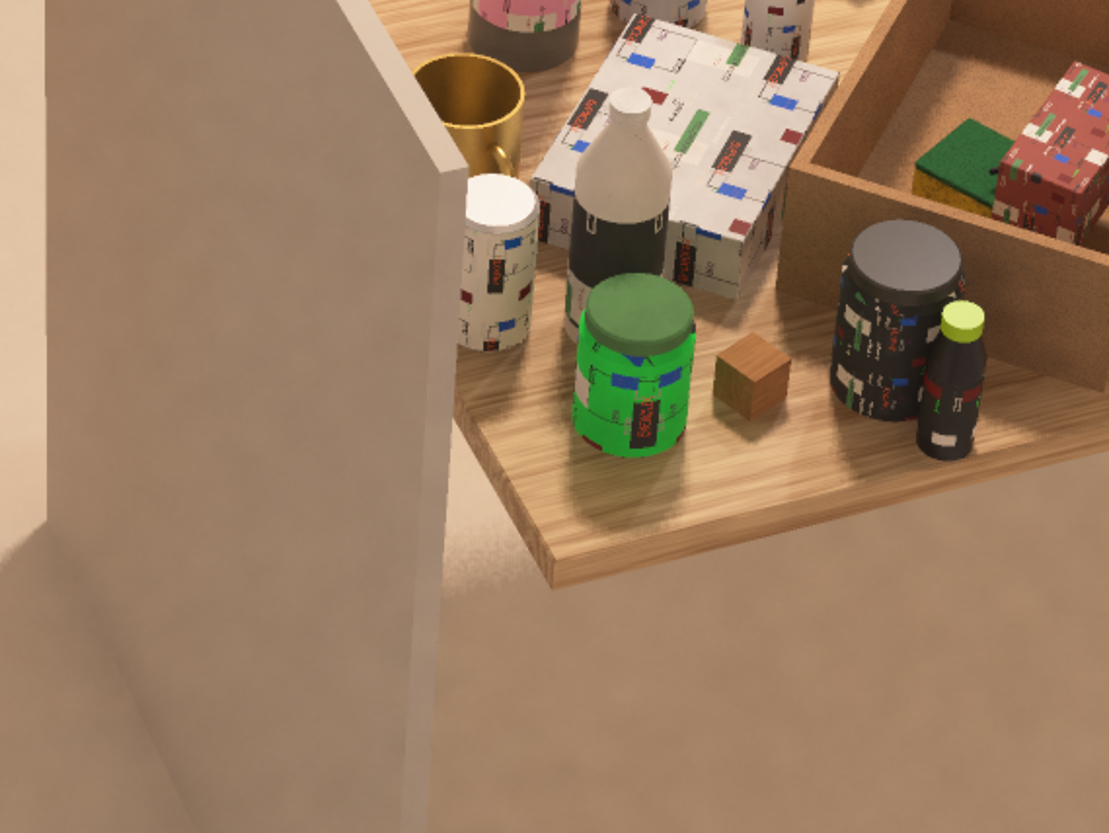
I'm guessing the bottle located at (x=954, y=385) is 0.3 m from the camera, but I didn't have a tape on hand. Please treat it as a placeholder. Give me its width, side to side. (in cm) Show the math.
Depth ≈ 362.4 cm
Opposite edges: (924, 376), (980, 384)
Span in pixels = √((980 − 924)² + (384 − 376)²) = 57 px
Focal length ≈ 5060 px
Actual span = depth × span in pixels / focal length = 362.4 × 57 / 5060 = 4.1 cm
